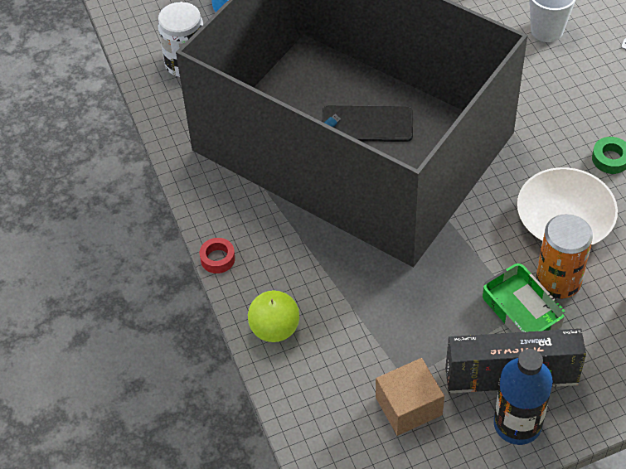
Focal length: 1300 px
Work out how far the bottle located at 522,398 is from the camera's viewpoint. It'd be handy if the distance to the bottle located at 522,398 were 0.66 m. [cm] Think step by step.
True span ≈ 6.3 cm
Opposite edges: (498, 392), (548, 401)
Span in the image = √((548 - 498)² + (401 - 392)²) = 51 px
Depth = focal length × true span / span in the image = 1300 × 6.3 / 51 = 160.6 cm
